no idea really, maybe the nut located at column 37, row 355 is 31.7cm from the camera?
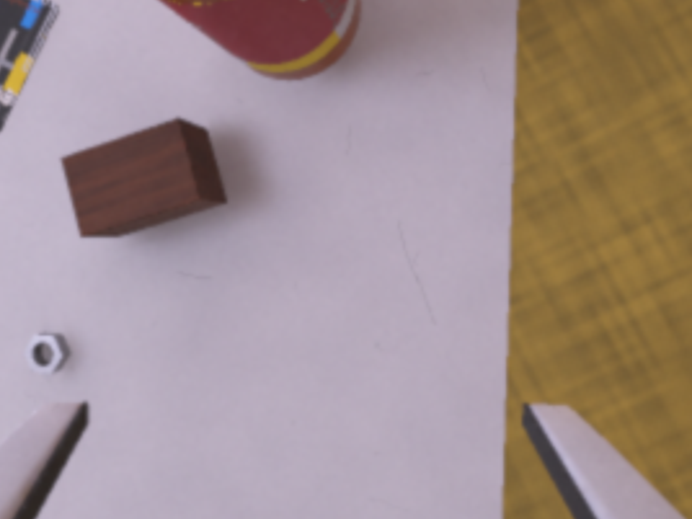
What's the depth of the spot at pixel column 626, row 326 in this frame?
roughly 24.5cm
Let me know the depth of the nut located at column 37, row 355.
roughly 27.1cm
